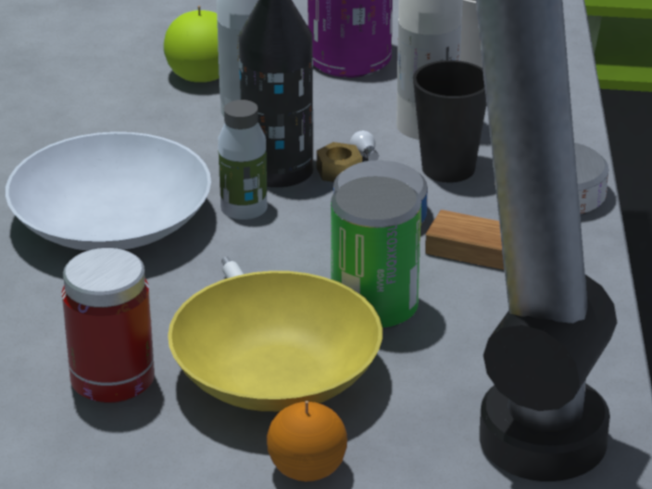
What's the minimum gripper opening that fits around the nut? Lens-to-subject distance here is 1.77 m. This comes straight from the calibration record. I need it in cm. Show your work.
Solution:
Depth = 177.0 cm (from the question)
Edge pixels: (318, 169), (357, 149)
Size in pixels = √((357 - 318)² + (169 - 149)²) = 44 px
Focal length ≈ 1880 px
True size = depth × size in pixels / focal length = 177.0 × 44 / 1880 = 4.1 cm
